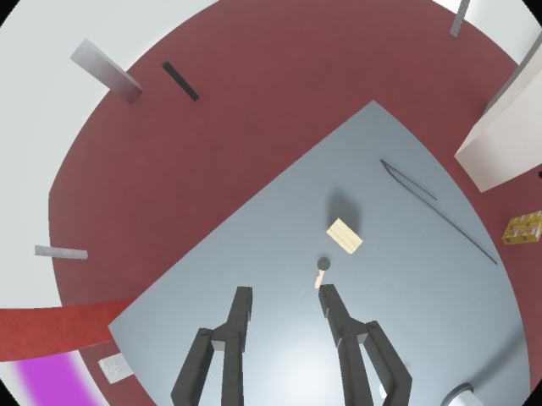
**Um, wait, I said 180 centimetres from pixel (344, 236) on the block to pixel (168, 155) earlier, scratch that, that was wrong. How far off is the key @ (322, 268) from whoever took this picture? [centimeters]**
Approx. 30.8 centimetres

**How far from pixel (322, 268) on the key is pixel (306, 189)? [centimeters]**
Approx. 13.7 centimetres

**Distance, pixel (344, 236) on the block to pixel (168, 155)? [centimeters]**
Approx. 182.5 centimetres

